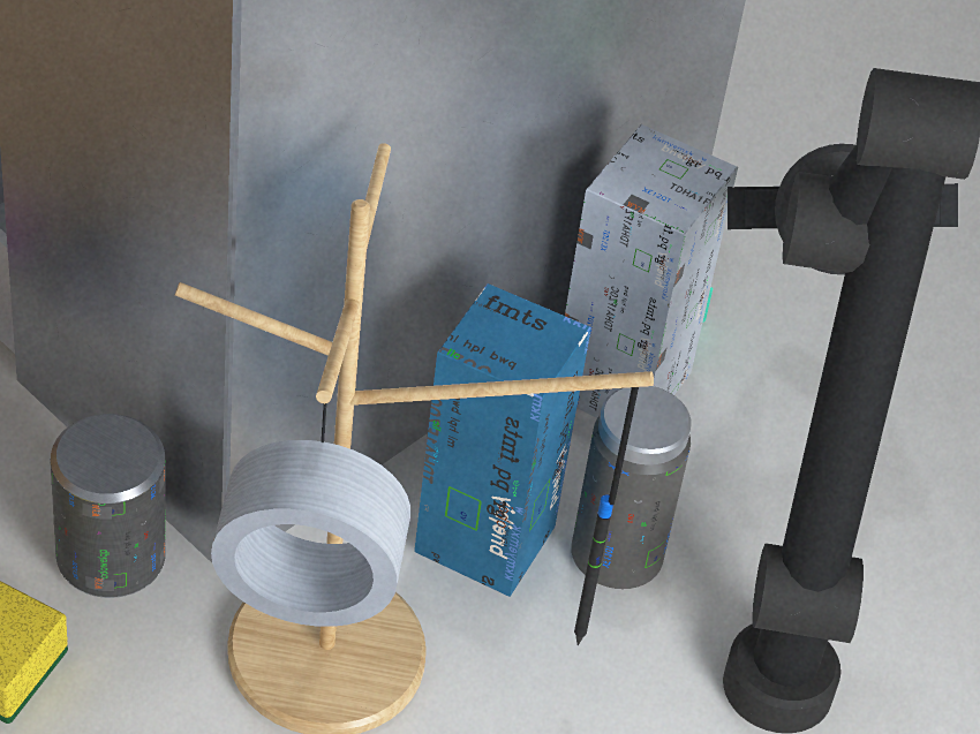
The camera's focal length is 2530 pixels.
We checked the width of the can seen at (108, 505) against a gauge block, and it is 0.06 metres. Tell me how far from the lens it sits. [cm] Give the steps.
Real size = 6.0 cm (your figure)
Edge pixels: (53, 507), (166, 504)
Size in pixels = √((166 − 53)² + (507 − 504)²) = 113 px
Depth = focal length × real size / size in pixels = 2530 × 6.0 / 113 = 134.3 cm
